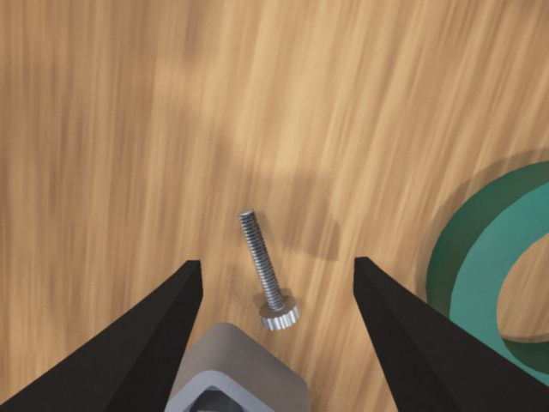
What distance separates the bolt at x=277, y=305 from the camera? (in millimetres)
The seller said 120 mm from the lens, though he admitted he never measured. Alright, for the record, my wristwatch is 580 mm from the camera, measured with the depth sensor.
The camera is 155 mm from the bolt at x=277, y=305.
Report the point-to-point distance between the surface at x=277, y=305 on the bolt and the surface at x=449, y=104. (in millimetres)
119 mm or so.
